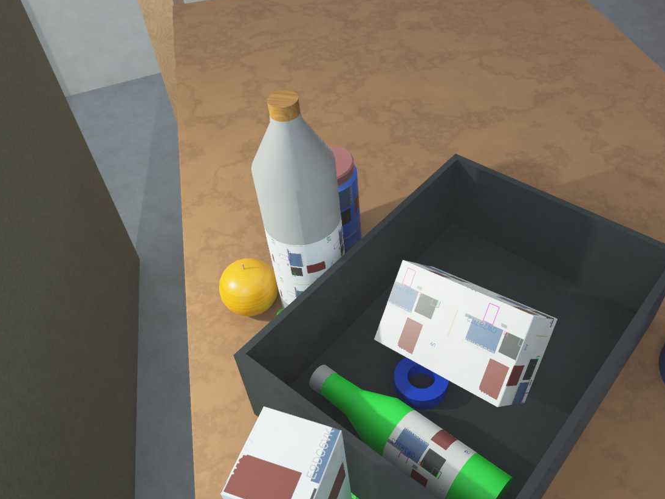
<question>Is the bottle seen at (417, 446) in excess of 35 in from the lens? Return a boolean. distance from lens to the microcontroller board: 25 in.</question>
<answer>False</answer>
